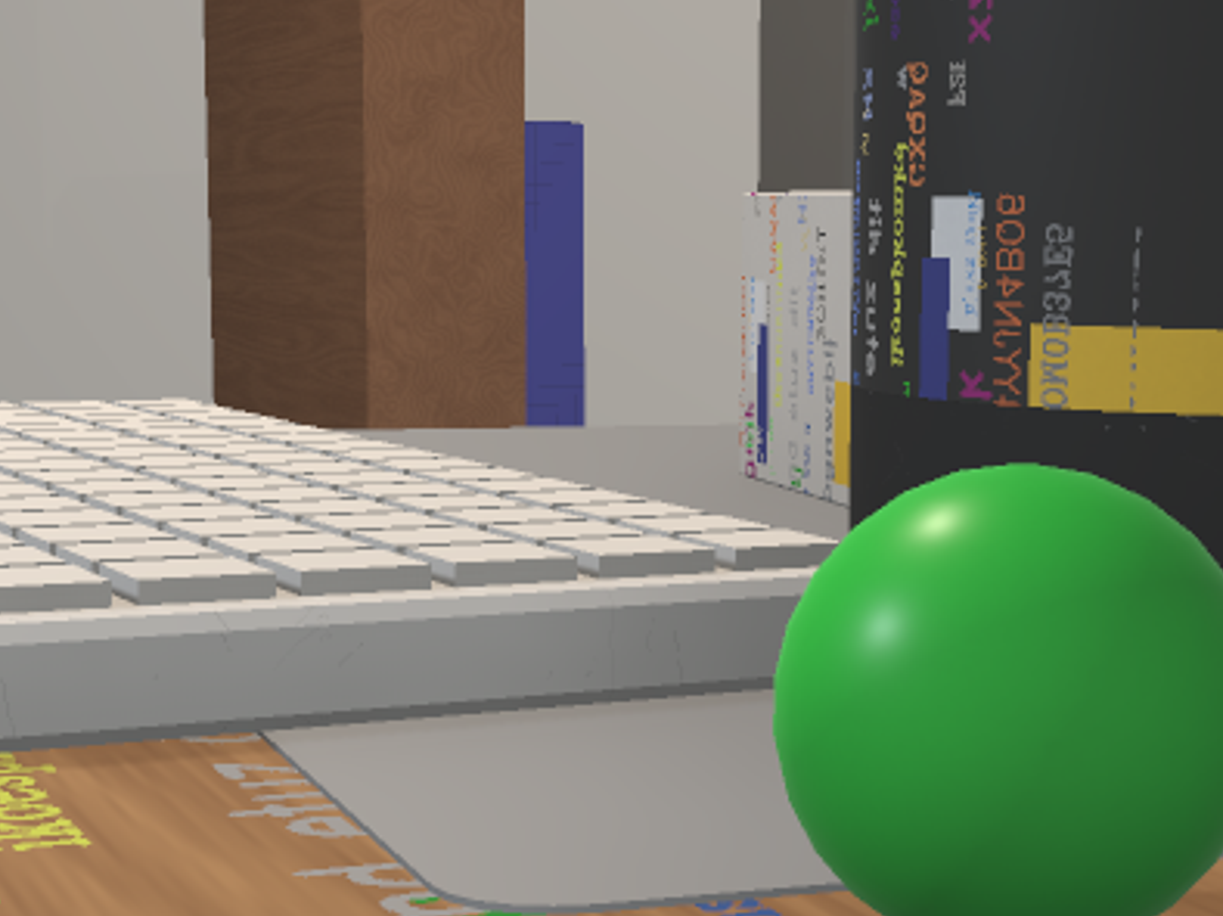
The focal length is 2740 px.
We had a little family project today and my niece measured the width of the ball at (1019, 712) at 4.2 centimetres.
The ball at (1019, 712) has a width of 4.2 centimetres.
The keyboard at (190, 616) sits 33.1 centimetres from the camera.
